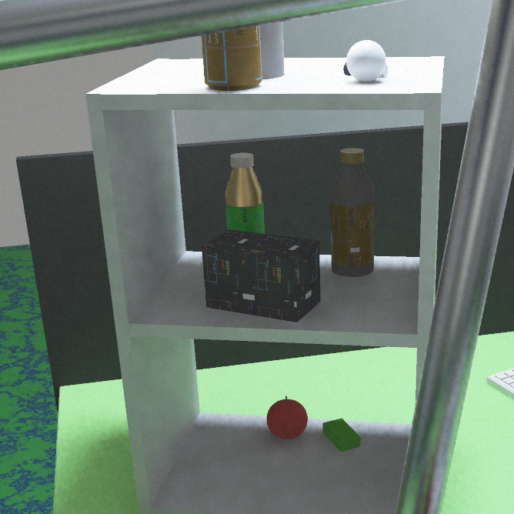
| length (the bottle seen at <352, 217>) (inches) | 6.5 |
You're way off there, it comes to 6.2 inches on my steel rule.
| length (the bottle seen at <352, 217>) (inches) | 6.2 |
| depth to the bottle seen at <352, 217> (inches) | 43.1 |
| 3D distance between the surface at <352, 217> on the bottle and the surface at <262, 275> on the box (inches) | 6.4 |
